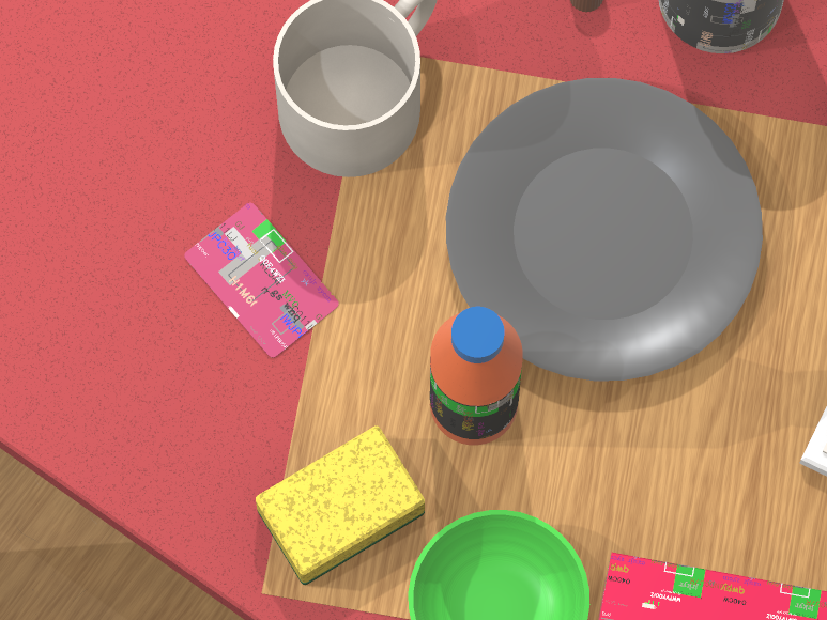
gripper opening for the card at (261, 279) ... 5 centimeters
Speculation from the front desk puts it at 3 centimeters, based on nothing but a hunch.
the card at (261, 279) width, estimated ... 5 centimeters
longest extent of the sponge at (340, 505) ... 9 centimeters
